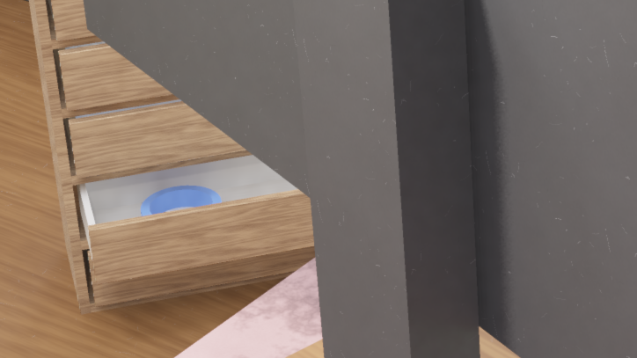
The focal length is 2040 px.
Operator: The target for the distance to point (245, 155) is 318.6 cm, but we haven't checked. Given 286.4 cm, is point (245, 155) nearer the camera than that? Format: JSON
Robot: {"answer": true}
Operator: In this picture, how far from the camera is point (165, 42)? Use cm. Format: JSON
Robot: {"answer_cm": 77.9}
